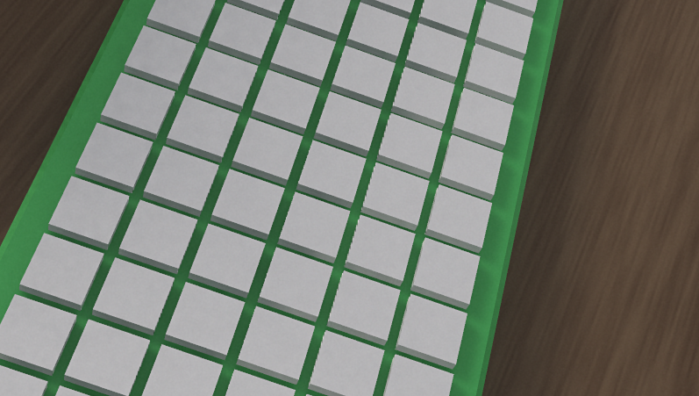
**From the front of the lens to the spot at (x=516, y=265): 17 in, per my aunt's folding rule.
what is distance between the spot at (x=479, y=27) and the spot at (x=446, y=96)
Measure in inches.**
1.5 in

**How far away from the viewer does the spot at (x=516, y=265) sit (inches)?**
17 in

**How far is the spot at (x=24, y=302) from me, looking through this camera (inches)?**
14.2 in

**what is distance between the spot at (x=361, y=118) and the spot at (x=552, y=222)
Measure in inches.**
3.1 in

